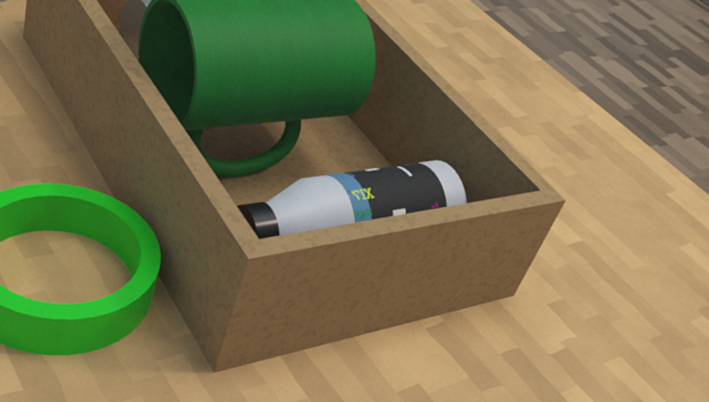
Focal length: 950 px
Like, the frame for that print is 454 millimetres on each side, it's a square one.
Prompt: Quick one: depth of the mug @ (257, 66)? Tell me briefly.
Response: The camera is separated from the mug @ (257, 66) by 506 millimetres.

